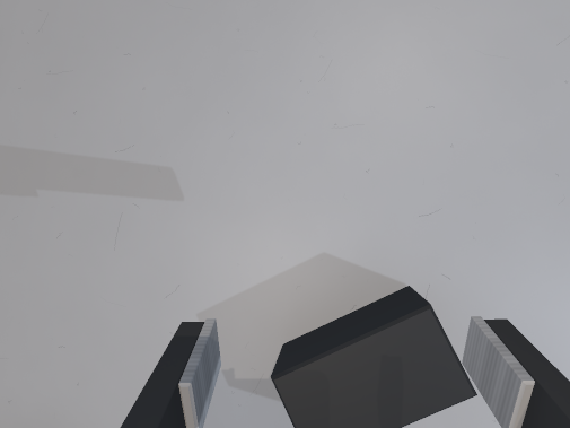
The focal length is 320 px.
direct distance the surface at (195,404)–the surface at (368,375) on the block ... 9.6 cm.
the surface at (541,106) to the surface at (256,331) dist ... 19.9 cm.
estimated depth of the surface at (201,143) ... 19.1 cm.
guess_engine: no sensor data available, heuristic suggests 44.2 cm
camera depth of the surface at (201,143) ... 19.1 cm.
